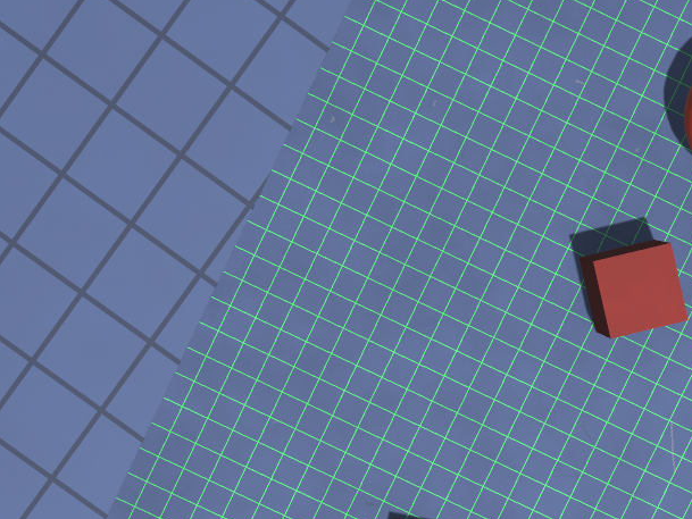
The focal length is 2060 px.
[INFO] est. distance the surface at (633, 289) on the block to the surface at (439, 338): 10cm
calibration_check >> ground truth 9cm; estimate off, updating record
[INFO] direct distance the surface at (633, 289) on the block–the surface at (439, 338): 9cm
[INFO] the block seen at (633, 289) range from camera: 89cm
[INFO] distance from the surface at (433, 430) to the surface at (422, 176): 11cm
